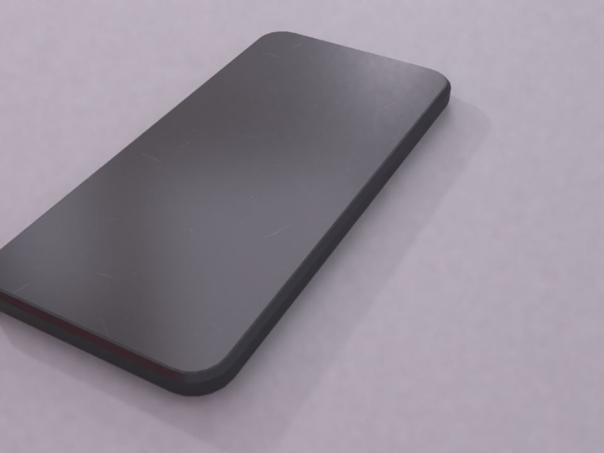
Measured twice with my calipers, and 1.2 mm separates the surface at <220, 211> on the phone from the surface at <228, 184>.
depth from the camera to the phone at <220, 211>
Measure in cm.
About 24.1 cm
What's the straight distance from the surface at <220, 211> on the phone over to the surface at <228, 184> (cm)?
About 1.2 cm, going by the photo. Is 1.2 mm a typo?
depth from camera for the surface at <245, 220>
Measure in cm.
About 23.8 cm
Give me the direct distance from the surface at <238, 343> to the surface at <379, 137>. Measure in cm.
About 9.5 cm
